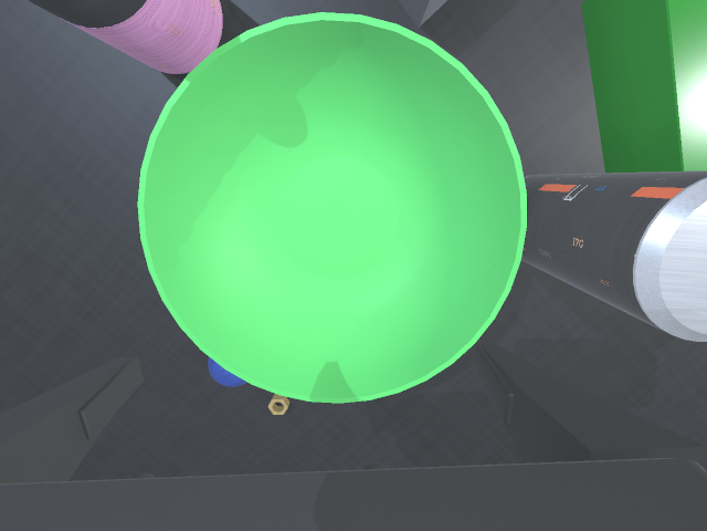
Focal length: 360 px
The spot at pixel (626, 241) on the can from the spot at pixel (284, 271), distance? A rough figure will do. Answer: Roughly 18 centimeters
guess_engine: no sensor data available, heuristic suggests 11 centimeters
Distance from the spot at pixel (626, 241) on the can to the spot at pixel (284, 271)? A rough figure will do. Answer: Roughly 18 centimeters
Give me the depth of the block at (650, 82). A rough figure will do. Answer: Roughly 18 centimeters
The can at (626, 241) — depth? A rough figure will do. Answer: Roughly 11 centimeters
